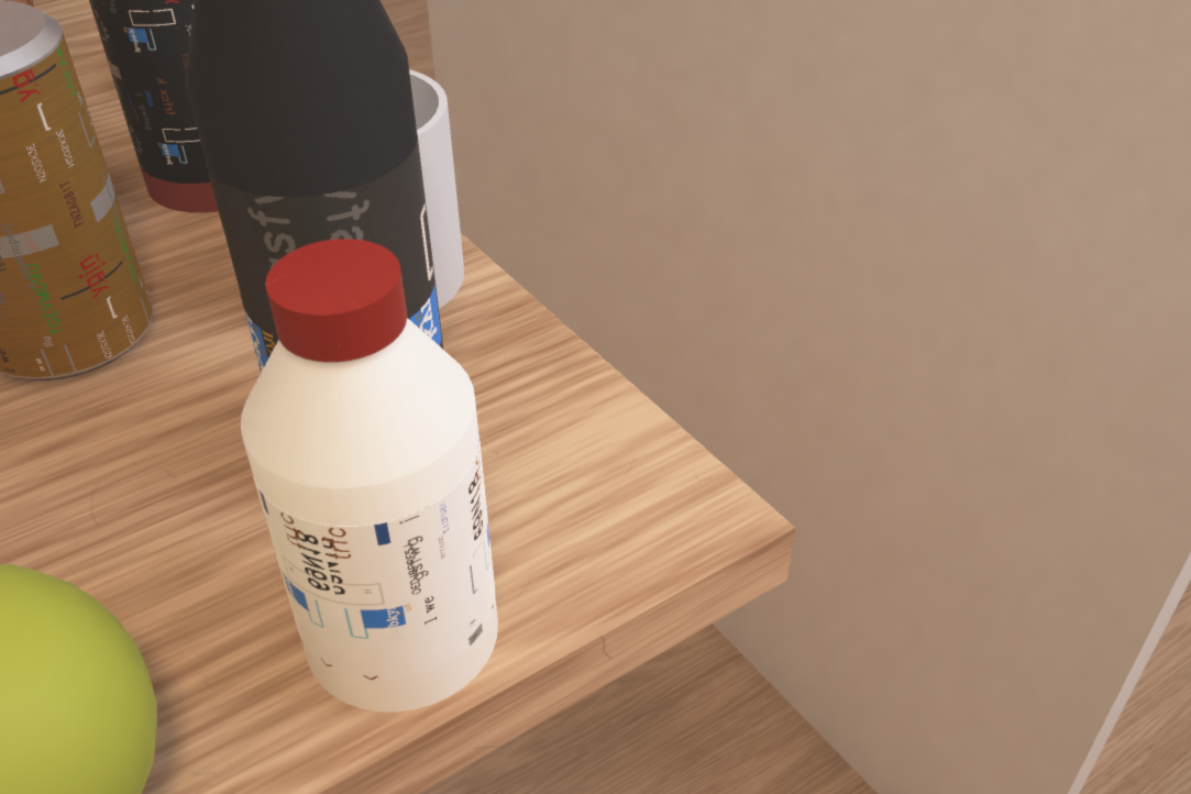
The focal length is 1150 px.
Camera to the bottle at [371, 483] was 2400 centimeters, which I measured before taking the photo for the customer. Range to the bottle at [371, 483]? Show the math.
2400 centimeters can't be right, so I'll go by the picture.
Physical size ≈ 5.4 cm
Edges: (262, 504), (479, 444)
Size in the image = √((479 - 262)² + (504 - 444)²) = 225 px
Depth = focal length × physical size / size in the image = 1150 × 5.4 / 225 = 27.6 cm
